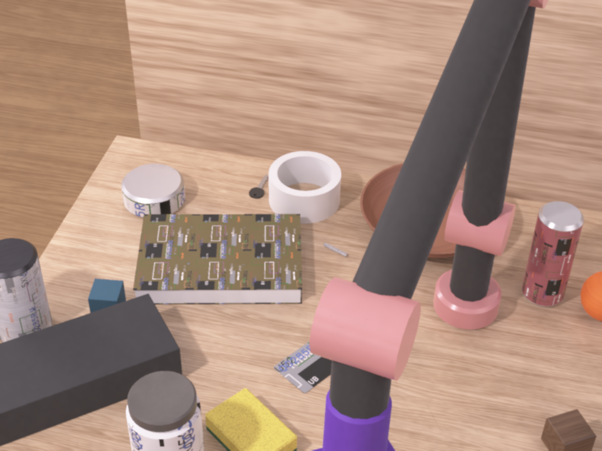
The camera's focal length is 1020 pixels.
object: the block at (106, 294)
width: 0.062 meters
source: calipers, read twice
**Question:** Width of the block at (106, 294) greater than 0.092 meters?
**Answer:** No.

